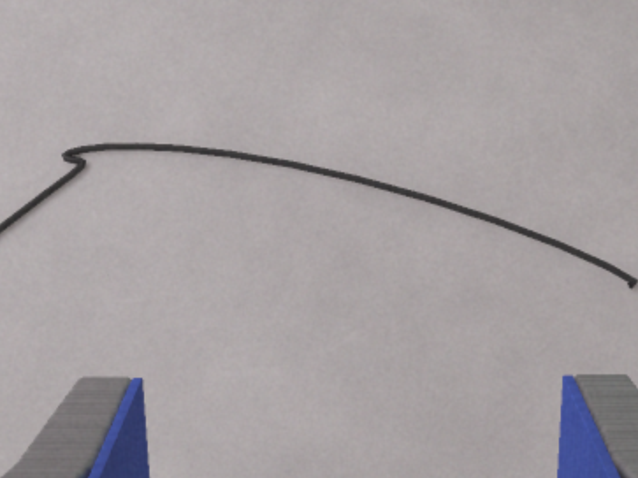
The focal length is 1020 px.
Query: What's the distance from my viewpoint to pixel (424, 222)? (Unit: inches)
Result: 16.8
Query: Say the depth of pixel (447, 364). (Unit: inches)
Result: 15.7
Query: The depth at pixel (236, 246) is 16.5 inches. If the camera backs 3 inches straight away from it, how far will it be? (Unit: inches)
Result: 19.5
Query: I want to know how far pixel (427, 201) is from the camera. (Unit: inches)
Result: 16.9
